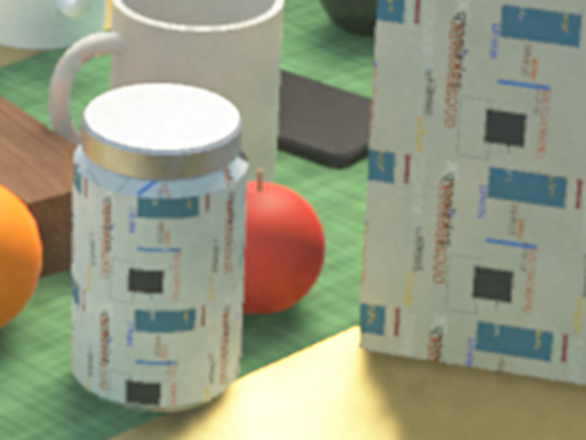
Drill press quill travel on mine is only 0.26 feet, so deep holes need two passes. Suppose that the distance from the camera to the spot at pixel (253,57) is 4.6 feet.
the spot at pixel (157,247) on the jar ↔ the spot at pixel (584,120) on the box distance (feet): 0.6
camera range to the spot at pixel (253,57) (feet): 4.6
